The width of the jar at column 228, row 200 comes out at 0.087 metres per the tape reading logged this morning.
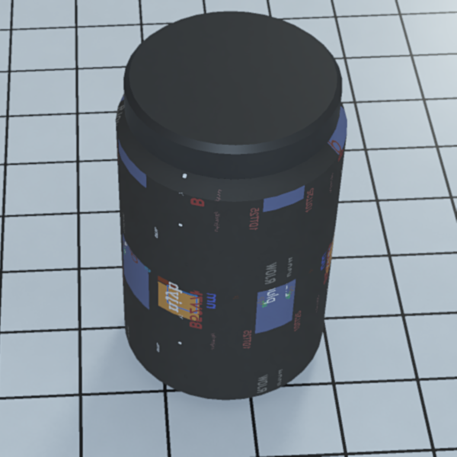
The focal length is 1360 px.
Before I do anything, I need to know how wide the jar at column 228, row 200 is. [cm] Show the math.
Physical size = 8.7 cm (from the question)
So the width is 8.7 cm.
